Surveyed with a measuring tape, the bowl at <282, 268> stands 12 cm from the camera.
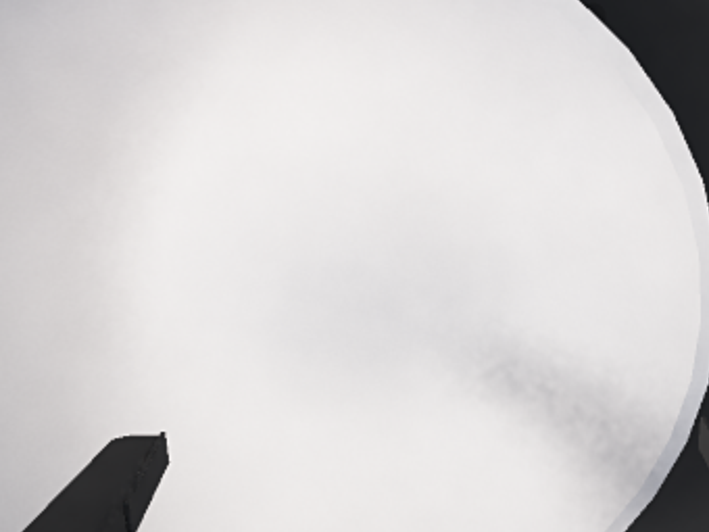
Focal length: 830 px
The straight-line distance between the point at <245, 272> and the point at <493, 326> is 3.7 cm.
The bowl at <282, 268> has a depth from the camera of 12 cm.
